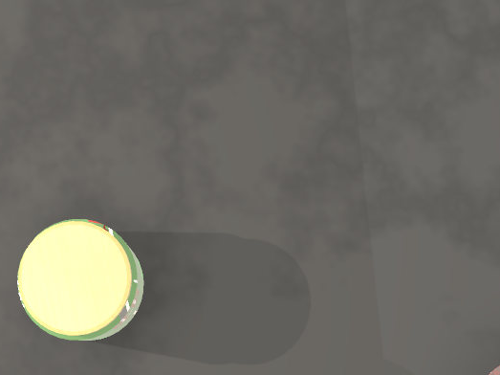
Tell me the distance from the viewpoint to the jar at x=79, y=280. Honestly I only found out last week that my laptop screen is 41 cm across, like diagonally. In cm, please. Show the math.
True size ≈ 6.8 cm
Opposite edges: (17, 279), (142, 279)
Size in the image = 142 - 17 = 125 px
Focal length ≈ 1540 px
Distance = focal length × true size / size in the image = 1540 × 6.8 / 125 = 83.8 cm
